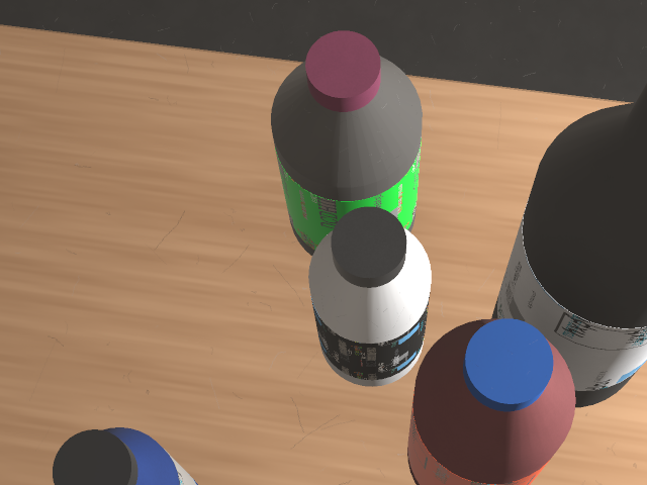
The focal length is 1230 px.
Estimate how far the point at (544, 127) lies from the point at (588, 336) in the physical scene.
7.8 inches

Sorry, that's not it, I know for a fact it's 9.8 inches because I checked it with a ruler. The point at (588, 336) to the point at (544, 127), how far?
9.8 inches

